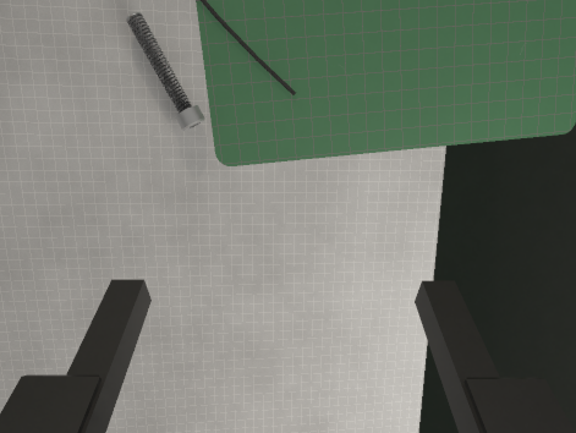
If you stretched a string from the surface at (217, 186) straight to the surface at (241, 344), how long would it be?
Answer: 136 mm
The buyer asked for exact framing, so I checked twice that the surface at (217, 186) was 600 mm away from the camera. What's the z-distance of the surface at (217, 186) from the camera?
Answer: 600 mm
